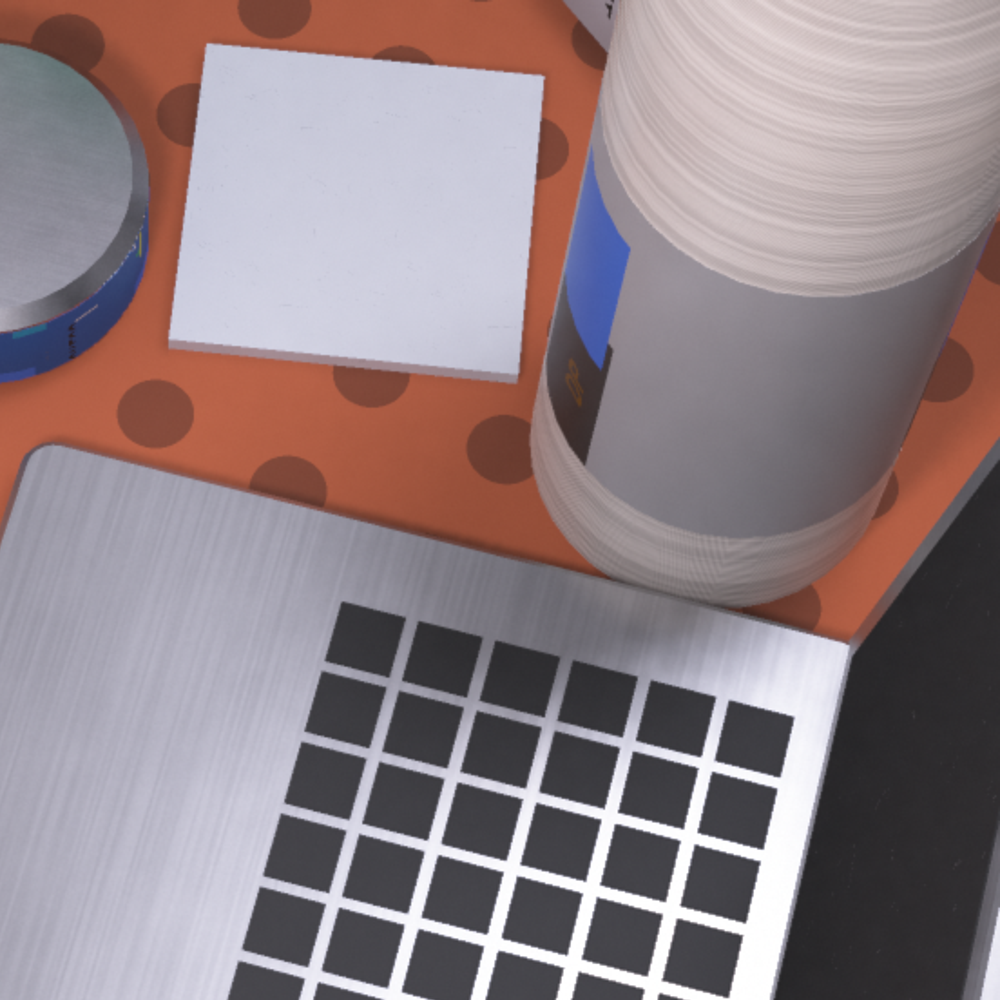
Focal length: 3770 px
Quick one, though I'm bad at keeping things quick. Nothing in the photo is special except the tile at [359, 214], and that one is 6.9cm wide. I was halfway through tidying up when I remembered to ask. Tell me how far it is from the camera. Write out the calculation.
True span ~ 6.9 cm, as given
Edge pixels: (186, 195), (529, 229)
Apparent span = sqrt((529 - 186)**2 + (229 - 195)**2) = 345 px
Depth = focal length * true span / apparent span = 3770 * 6.9 / 345 = 75.4 cm
